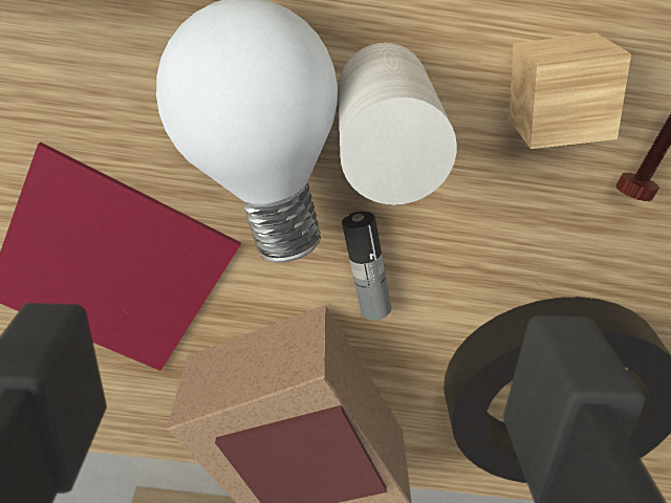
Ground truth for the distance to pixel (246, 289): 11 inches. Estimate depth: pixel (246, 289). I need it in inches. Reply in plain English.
It's 11 inches.

